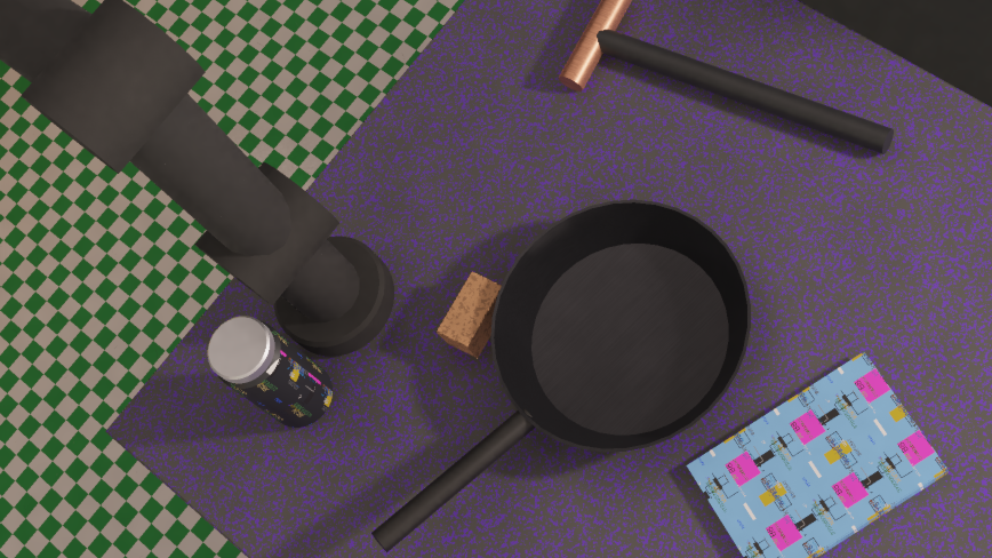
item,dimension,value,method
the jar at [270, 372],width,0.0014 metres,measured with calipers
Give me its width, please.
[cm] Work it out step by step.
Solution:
0.0014 metres can't be right, so I'll go by the picture.
Depth ≈ 152.5 cm
Edge pixels: (249, 400), (290, 343)
Size in the image = √((290 − 249)² + (400 − 343)²) = 70 px
Focal length ≈ 1710 px
Physical size = depth × size in the image ÷ focal length = 152.5 × 70 ÷ 1710 = 6.2 cm
